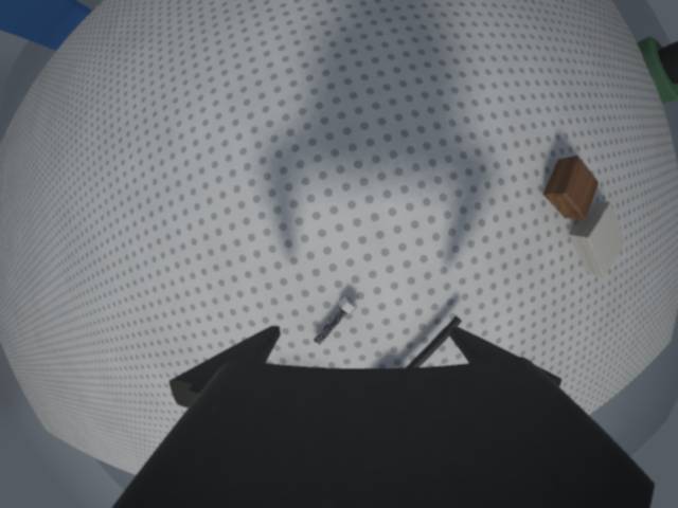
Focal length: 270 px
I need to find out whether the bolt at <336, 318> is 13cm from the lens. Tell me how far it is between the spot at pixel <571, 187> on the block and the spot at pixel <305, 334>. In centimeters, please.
20
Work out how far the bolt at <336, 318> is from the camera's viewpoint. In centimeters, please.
15.8
